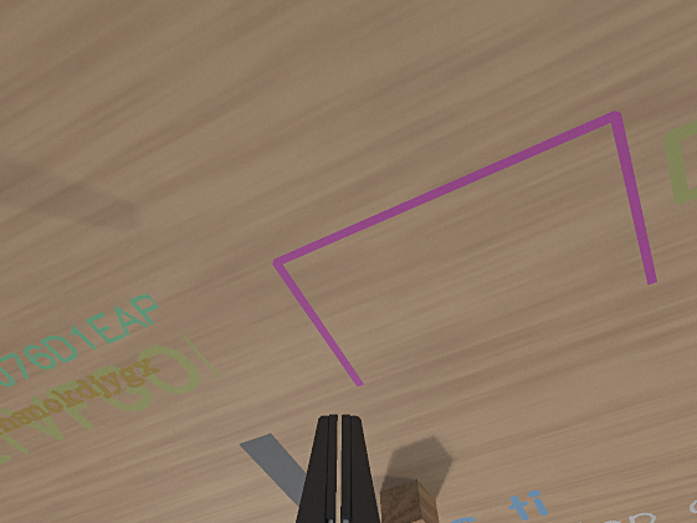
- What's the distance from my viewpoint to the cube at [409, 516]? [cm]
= 23.8
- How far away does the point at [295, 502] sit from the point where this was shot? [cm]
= 26
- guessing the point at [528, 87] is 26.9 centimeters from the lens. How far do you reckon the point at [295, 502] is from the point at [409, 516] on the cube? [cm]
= 5.7
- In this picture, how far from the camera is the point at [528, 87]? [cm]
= 15.2
